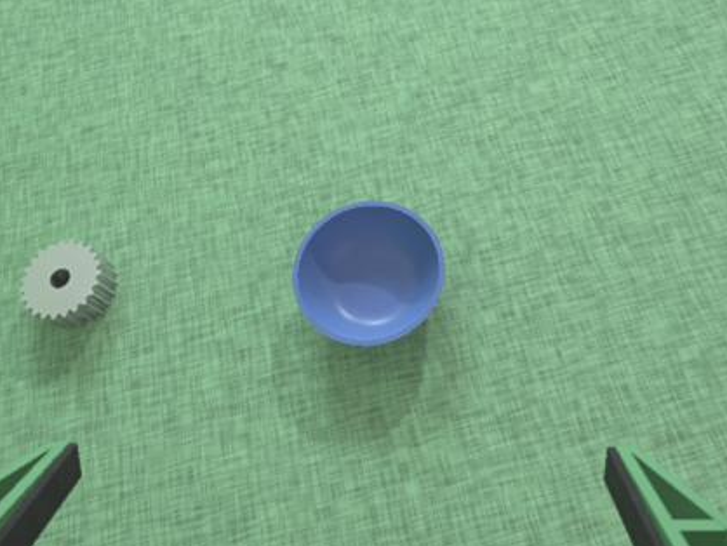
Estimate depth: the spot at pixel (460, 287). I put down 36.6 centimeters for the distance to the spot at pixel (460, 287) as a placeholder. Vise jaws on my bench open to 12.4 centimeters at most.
37.2 centimeters.
